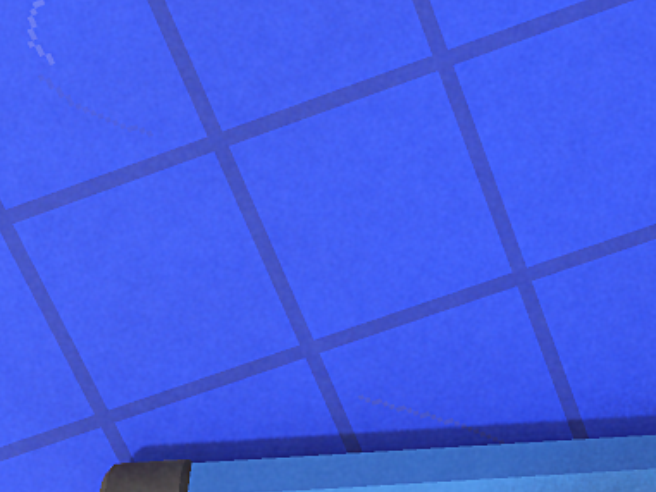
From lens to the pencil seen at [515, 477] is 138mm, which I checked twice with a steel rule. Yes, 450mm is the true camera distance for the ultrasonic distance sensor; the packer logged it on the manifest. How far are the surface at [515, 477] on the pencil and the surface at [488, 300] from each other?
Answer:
22mm
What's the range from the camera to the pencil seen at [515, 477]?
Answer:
138mm
